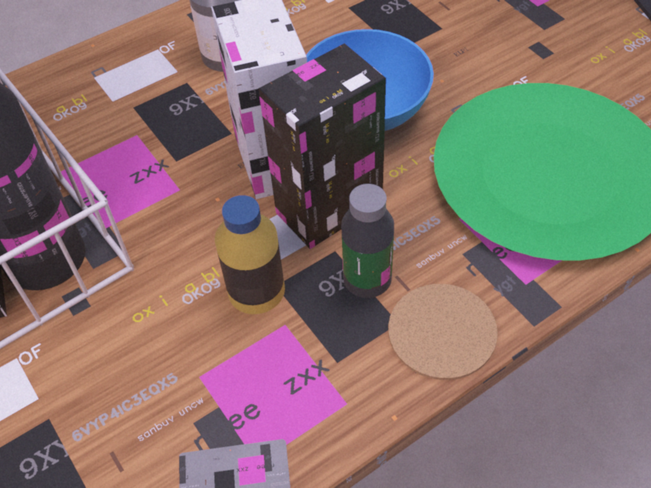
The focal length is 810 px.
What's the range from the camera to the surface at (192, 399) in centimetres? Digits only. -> 68.6
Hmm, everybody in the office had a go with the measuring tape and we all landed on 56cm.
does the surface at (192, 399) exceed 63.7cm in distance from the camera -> No
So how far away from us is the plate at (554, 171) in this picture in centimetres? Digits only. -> 66.5
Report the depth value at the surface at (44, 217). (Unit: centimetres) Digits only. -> 56.9
